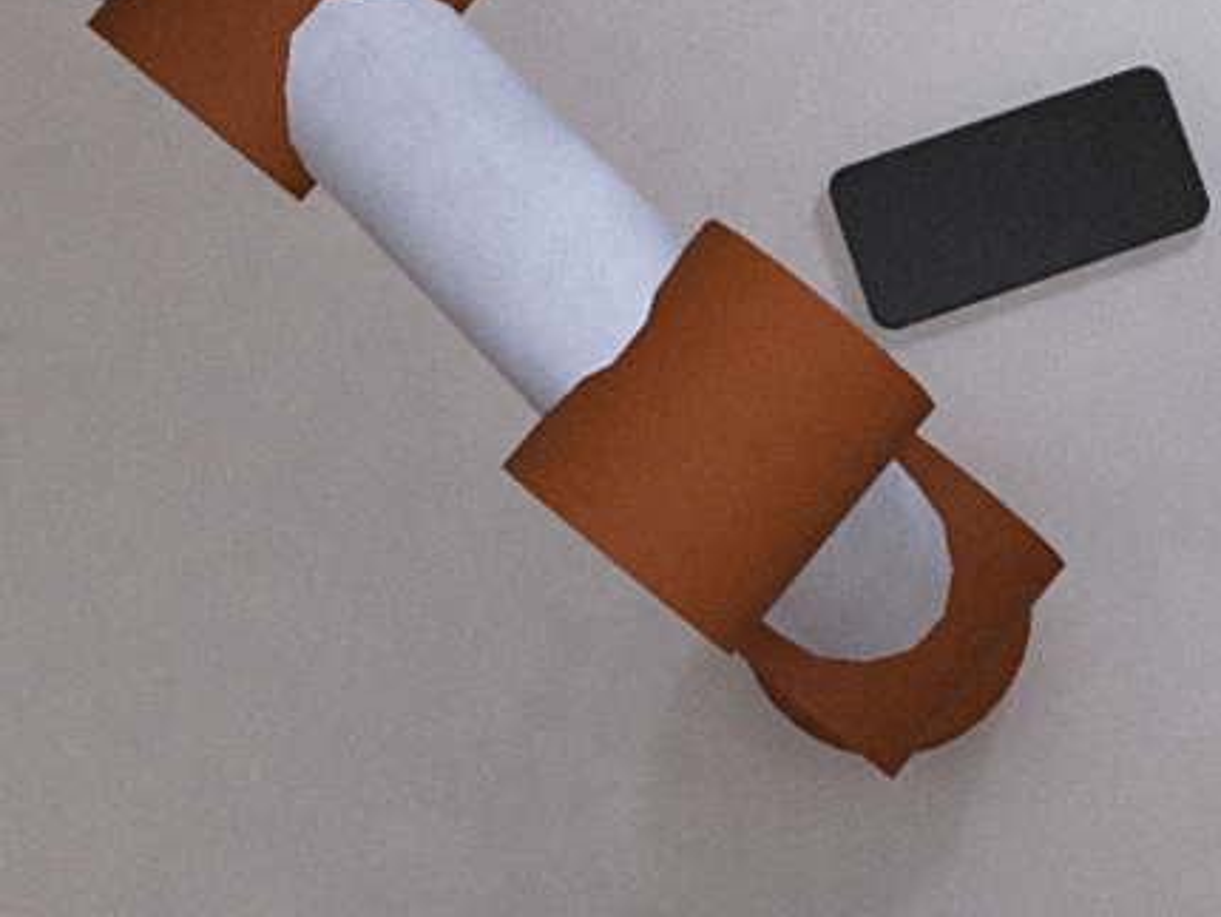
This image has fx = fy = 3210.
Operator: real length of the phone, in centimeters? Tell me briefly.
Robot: Around 16cm long.
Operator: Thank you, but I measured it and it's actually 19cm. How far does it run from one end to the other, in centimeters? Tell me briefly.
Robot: 19cm end to end.
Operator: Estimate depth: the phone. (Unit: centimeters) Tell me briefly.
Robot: 171cm from the camera.
